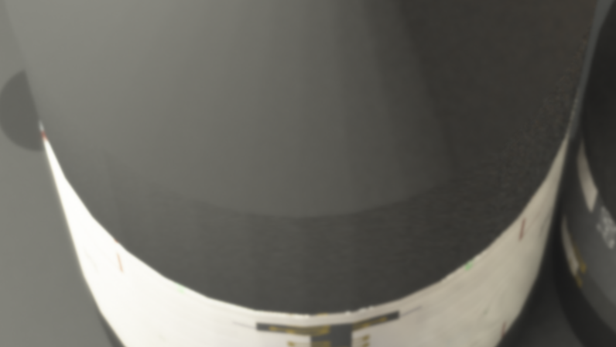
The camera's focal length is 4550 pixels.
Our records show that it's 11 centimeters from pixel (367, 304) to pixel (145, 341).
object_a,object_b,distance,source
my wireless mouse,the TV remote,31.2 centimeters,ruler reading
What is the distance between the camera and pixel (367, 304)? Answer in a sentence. The z-distance from the camera to pixel (367, 304) is 82.3 centimeters.
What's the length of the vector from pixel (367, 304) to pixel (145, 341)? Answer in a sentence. Measured in 3D, the distance from pixel (367, 304) to pixel (145, 341) is 11 centimeters.
